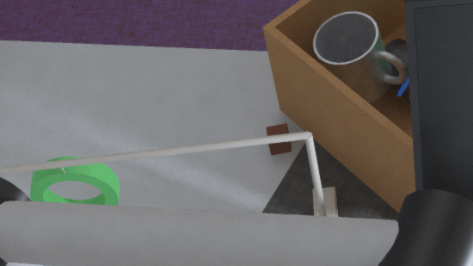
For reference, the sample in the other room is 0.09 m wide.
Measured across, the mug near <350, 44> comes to 0.07 m.
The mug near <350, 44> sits 1.53 m from the camera.
